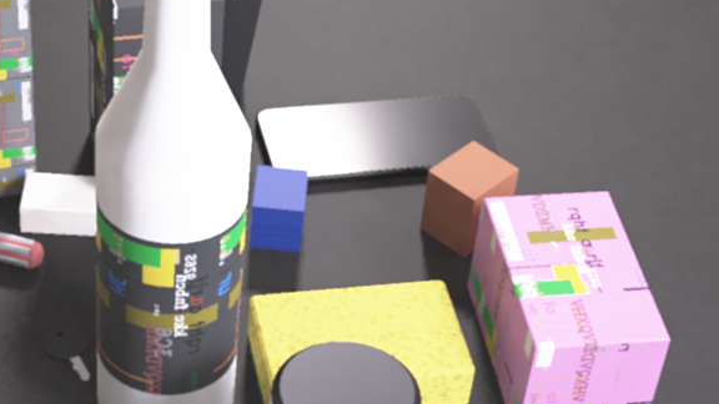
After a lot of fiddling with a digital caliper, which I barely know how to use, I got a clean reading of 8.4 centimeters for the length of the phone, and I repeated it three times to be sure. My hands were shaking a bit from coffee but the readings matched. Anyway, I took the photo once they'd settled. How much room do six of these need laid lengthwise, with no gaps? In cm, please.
50.4 centimeters
